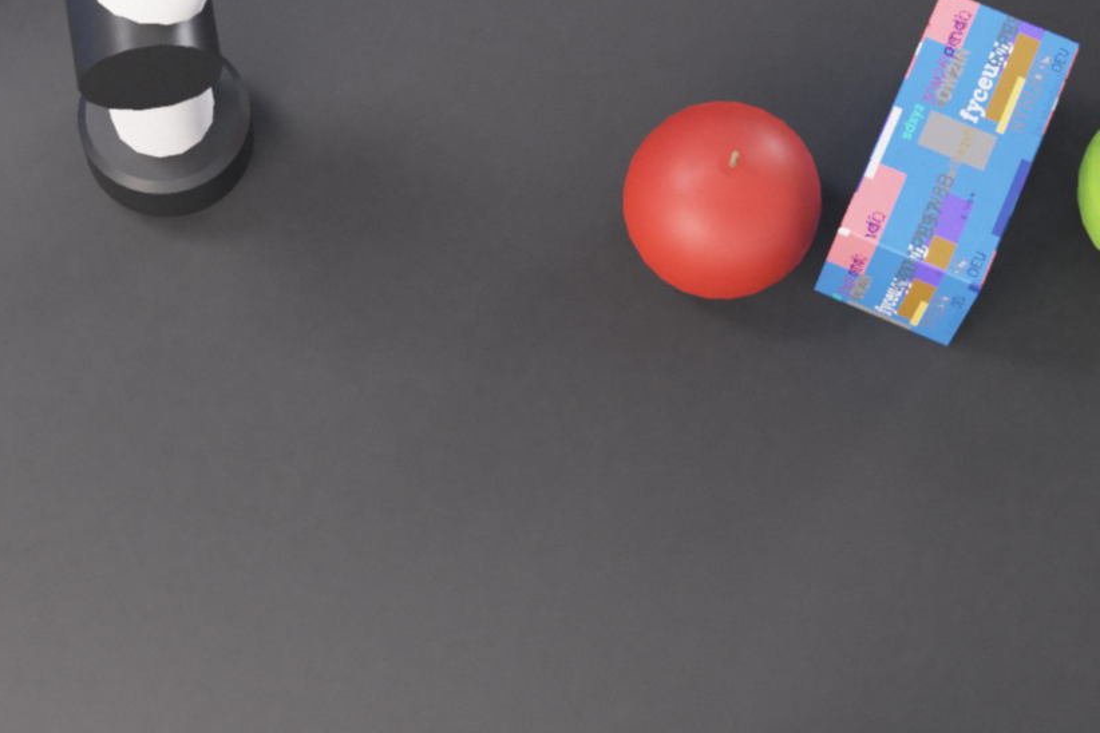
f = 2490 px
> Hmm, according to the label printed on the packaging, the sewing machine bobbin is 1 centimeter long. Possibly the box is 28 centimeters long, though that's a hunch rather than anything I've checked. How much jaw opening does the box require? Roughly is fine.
6 centimeters.
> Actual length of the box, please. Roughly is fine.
14 centimeters.
